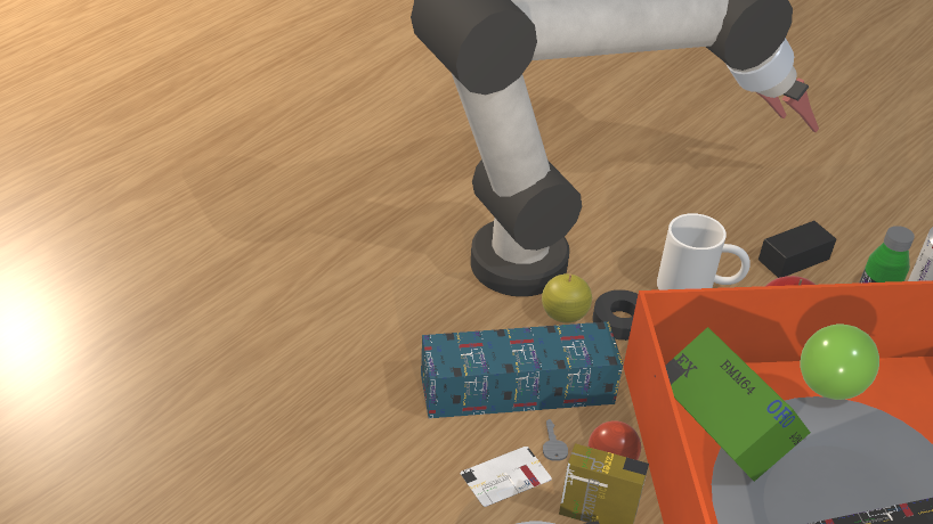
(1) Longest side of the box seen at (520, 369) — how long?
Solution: 0.22 meters.
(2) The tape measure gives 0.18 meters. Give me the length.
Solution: 0.18 meters.
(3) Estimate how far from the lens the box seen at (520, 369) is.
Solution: 1.08 meters.
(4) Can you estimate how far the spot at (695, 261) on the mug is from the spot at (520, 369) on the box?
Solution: 0.23 meters.
